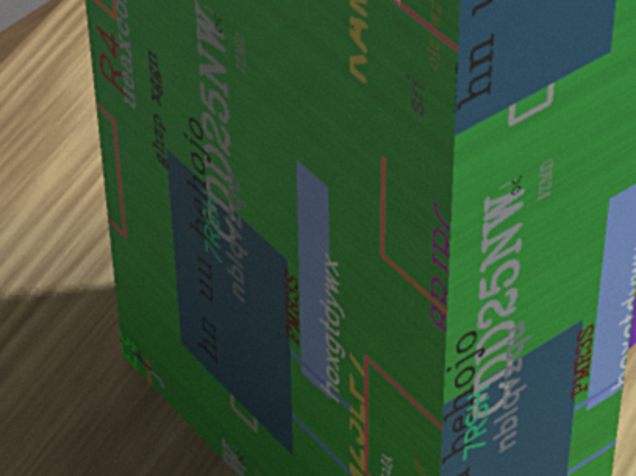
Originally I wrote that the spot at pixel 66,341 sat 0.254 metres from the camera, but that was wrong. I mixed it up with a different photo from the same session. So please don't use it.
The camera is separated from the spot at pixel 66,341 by 0.442 metres.
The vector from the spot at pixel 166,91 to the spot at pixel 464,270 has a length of 0.072 metres.
